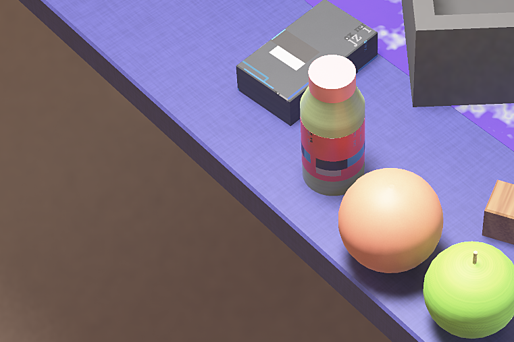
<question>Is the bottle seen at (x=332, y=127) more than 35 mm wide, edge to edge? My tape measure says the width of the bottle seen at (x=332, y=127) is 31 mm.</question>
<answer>No</answer>
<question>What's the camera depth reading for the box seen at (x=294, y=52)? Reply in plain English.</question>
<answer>876 mm.</answer>
